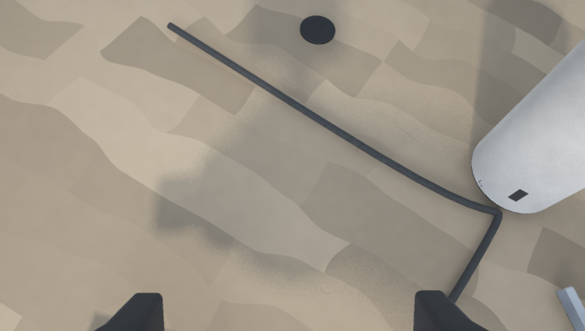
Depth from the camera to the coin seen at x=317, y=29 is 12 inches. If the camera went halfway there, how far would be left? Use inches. That comes to 6 inches.
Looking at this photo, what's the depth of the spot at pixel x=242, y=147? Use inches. The camera is 10 inches from the spot at pixel x=242, y=147.
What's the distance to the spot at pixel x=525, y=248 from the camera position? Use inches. The camera is 10 inches from the spot at pixel x=525, y=248.
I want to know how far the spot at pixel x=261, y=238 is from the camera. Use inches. It's 9 inches away.
